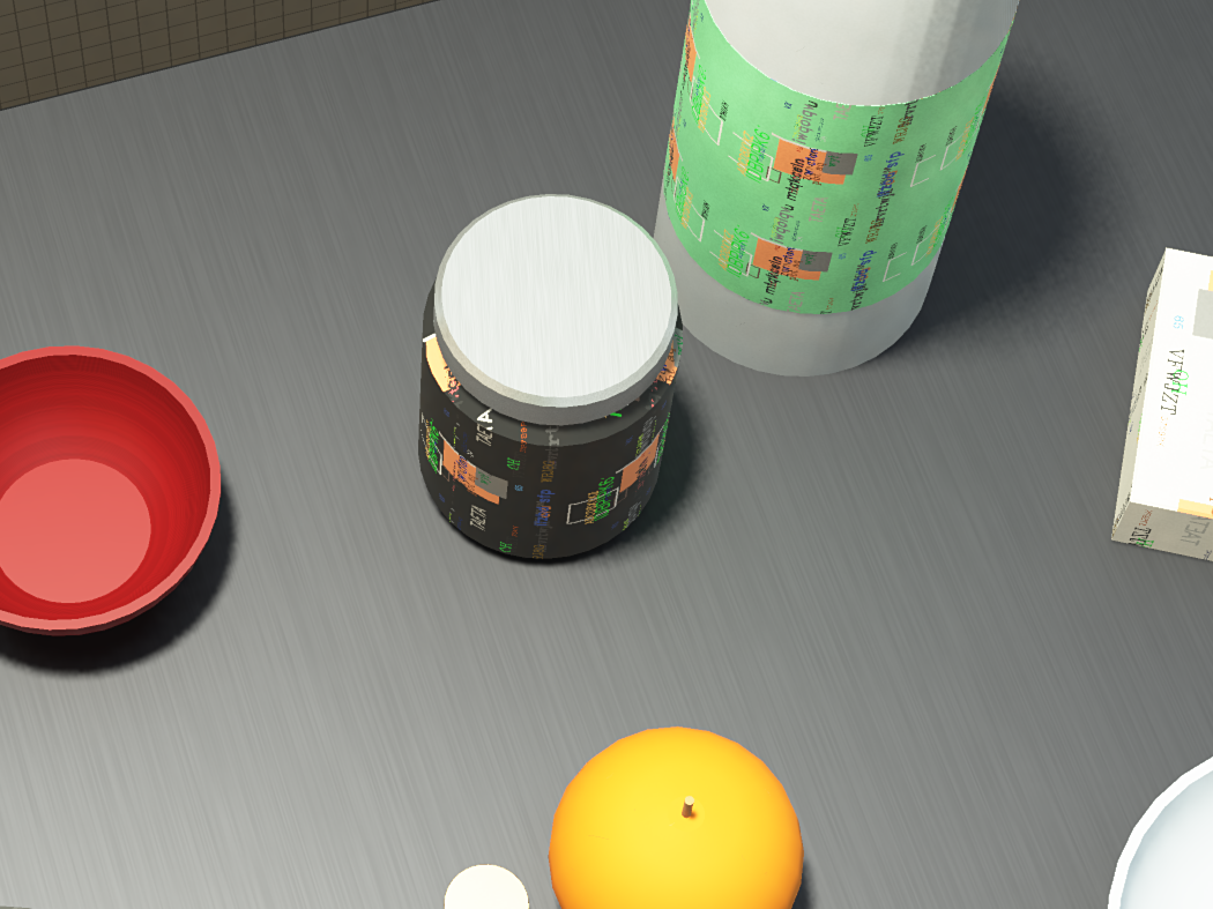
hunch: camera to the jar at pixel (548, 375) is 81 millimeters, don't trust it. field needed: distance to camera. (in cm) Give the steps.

Real size ≈ 7.1 cm
Endpoints: (421, 371), (675, 381)
Apparent size = √((675 - 421)² + (381 - 371)²) = 254 px
Focal length ≈ 3310 px
Distance from the camera = focal length × real size / apparent size = 3310 × 7.1 / 254 = 92.5 cm
